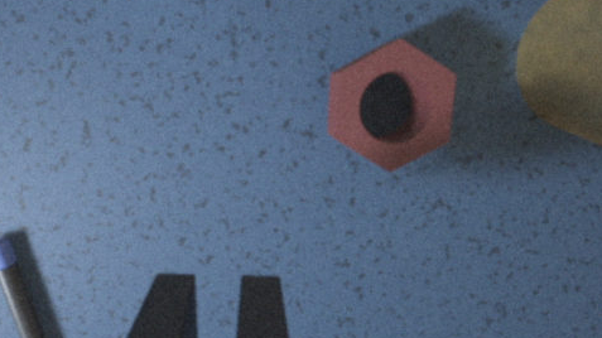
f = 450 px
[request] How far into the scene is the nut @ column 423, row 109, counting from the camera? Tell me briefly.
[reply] Estimated at 16.2 centimeters.
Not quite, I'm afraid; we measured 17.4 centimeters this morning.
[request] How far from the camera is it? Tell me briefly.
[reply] 17.4 centimeters, as you mentioned.
